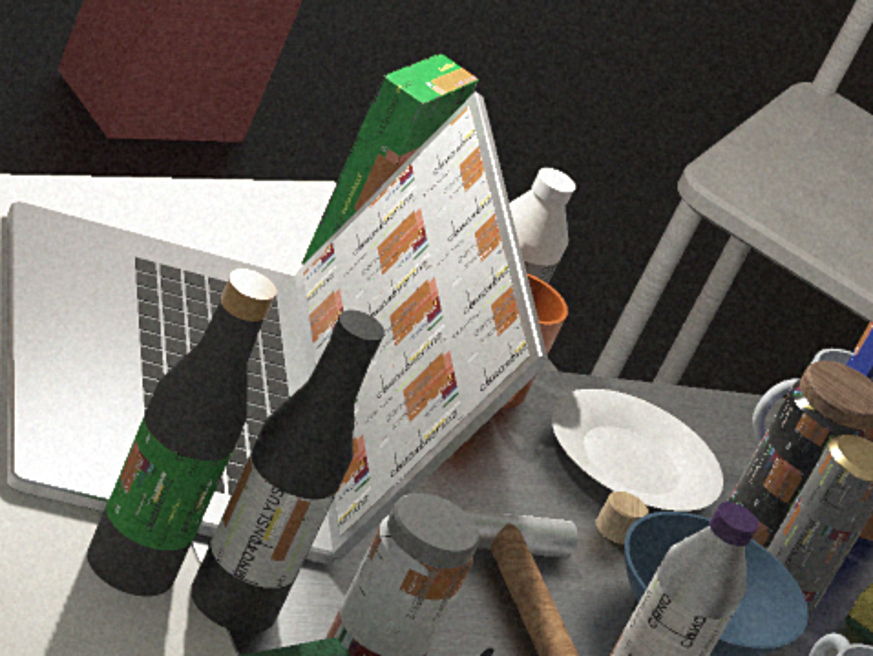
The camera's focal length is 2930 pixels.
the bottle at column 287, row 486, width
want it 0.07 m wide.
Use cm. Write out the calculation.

Depth: about 184.1 cm
Opposite edges: (253, 450), (337, 490)
Span in the image = sqrt((337 - 253)^2 + (490 - 450)^2) = 93 px
True span = depth * span in the image / focal length = 184.1 * 93 / 2930 = 5.8 cm
